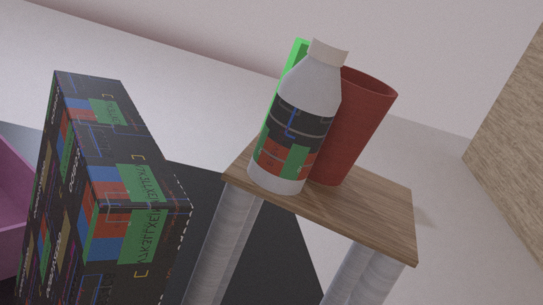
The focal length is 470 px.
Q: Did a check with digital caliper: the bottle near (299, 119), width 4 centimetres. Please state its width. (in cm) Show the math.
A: Real span = 4.0 cm (given)
So the width is 4.0 cm.
